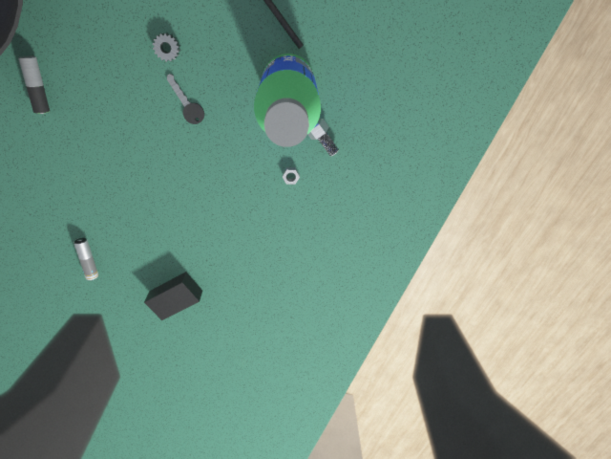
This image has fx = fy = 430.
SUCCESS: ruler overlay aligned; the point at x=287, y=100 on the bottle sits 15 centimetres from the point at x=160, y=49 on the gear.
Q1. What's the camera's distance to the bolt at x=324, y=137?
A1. The distance from the camera to the bolt at x=324, y=137 is 35.9 centimetres.

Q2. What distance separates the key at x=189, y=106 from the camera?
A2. The z-distance from the camera to the key at x=189, y=106 is 35.3 centimetres.

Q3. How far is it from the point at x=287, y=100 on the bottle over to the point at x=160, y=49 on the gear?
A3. Between the point at x=287, y=100 on the bottle and the point at x=160, y=49 on the gear, the distance is 15 centimetres.

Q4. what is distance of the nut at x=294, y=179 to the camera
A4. The nut at x=294, y=179 is at a depth of 38.5 centimetres.

